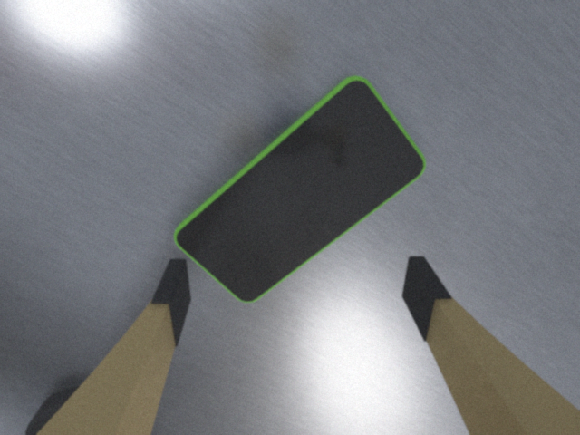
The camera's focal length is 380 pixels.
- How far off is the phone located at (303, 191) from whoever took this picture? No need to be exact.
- 23 cm
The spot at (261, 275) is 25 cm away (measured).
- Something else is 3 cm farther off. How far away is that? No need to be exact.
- 28 cm
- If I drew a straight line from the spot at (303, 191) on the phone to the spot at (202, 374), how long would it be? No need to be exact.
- 17 cm
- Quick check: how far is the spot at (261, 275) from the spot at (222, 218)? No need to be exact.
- 5 cm
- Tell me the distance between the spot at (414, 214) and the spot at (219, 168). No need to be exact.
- 13 cm
